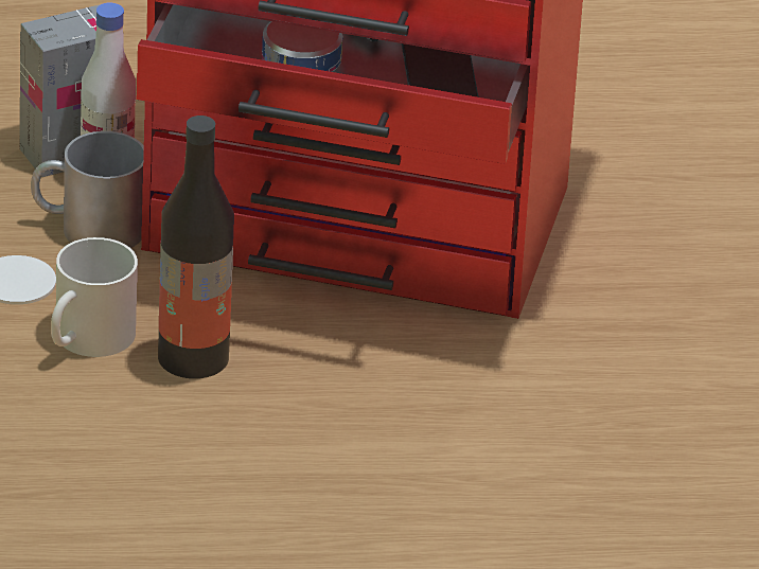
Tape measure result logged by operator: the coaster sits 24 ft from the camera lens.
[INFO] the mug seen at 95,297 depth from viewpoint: 23 ft
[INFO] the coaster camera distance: 24 ft
